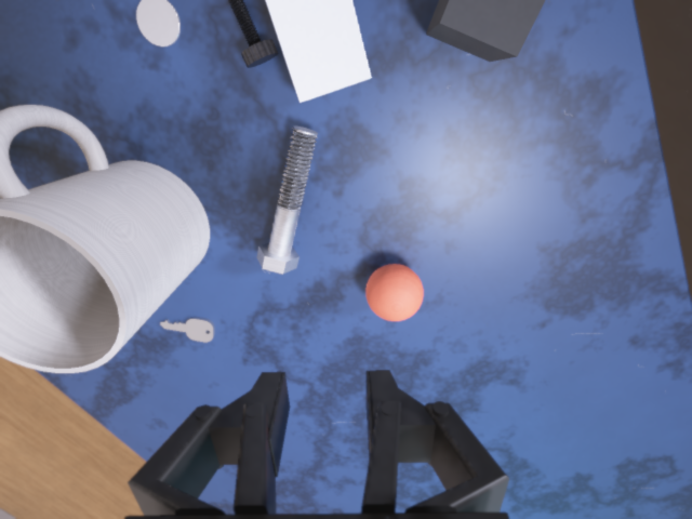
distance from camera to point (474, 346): 0.29 m
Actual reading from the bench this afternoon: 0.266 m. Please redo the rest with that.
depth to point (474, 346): 0.266 m
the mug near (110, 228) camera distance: 0.153 m
